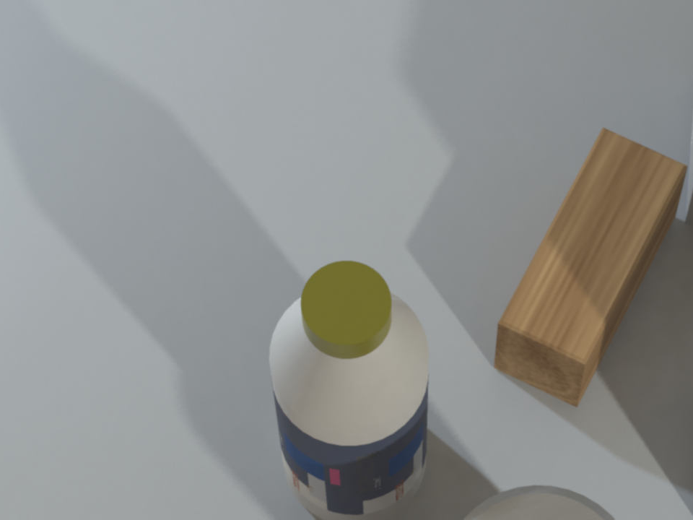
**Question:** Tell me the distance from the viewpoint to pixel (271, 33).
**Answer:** ~106.4 centimeters

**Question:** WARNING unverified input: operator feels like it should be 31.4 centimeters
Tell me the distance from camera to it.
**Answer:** ~106.4 centimeters

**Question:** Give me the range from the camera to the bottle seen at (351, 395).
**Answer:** ~86.5 centimeters

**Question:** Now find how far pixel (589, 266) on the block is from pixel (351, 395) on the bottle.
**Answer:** ~14.1 centimeters

